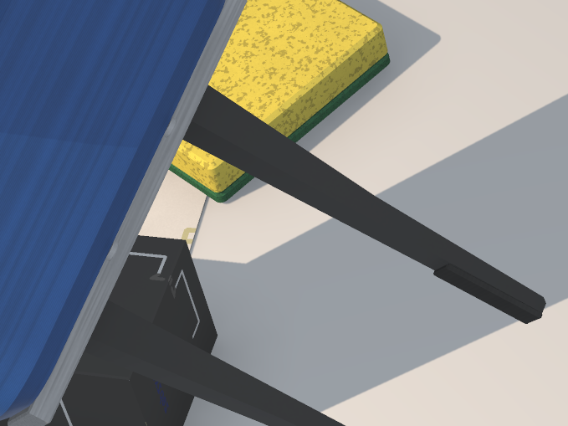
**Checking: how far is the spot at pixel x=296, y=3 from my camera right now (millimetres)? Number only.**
1242

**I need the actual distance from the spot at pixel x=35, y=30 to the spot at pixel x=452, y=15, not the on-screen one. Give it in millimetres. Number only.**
644

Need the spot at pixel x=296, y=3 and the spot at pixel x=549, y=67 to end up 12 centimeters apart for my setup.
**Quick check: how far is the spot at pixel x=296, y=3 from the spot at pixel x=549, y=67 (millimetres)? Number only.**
121

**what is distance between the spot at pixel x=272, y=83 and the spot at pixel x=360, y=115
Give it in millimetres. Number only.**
45

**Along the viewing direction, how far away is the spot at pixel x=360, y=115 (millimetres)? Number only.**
1224

